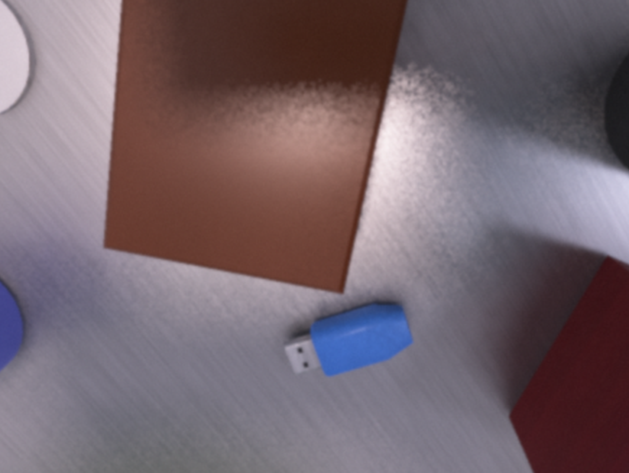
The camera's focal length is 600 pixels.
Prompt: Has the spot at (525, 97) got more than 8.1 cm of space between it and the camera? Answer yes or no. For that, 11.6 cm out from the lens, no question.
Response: Yes

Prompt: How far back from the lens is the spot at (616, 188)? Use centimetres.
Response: 12 cm from the camera.

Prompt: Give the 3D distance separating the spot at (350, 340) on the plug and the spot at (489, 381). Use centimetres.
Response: It comes to 3.5 cm.

